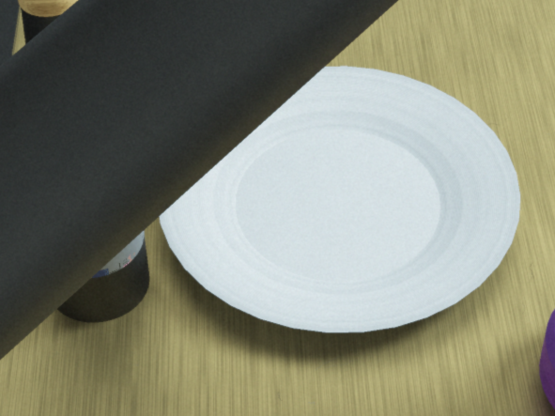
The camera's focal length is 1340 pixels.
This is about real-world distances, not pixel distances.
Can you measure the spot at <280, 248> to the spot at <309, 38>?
roughly 48.4 cm
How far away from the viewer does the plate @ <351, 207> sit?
roughly 82.2 cm
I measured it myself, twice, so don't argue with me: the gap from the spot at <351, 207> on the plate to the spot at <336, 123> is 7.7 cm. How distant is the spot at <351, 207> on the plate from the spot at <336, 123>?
7.7 cm
